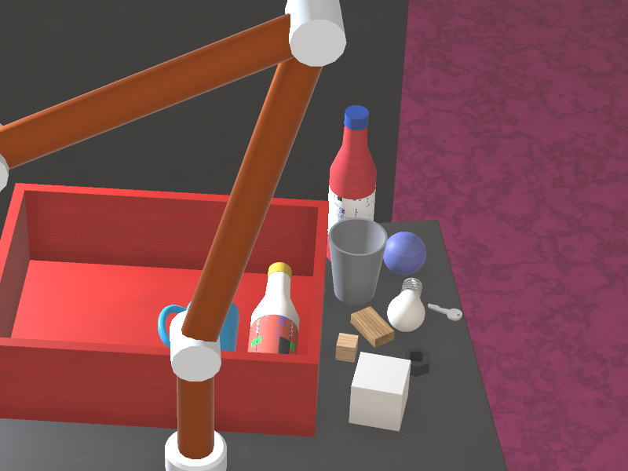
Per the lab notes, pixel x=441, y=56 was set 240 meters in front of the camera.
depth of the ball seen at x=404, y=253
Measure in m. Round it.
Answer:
2.5 meters
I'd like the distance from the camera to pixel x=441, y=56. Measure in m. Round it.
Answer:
About 4.3 meters, going by the photo. Is 240 meters a typo?
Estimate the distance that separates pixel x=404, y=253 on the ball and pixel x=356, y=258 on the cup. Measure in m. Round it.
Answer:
0.1 meters
